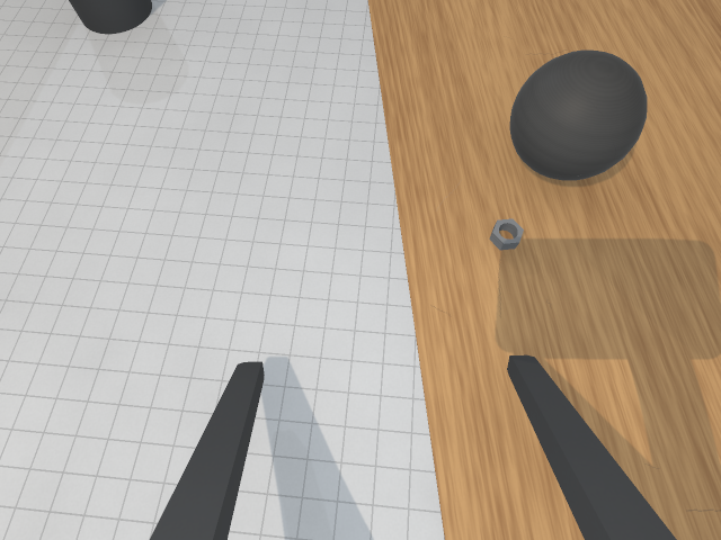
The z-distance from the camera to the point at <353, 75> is 19.3 centimetres.
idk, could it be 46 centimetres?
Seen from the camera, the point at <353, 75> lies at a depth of 19.3 centimetres.
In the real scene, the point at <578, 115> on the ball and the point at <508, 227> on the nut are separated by 4.2 centimetres, point to point.
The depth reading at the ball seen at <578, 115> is 13.4 centimetres.
